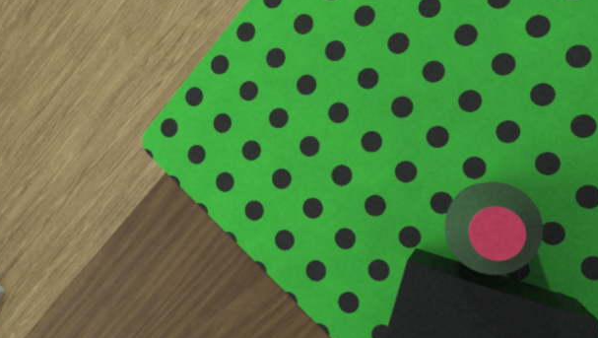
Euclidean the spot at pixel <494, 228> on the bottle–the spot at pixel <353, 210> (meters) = 0.192
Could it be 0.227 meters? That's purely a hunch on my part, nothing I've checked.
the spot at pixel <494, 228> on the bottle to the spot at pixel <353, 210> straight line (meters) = 0.192
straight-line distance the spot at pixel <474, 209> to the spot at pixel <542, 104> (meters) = 0.166
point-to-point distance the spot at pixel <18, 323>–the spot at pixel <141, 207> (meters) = 1.151
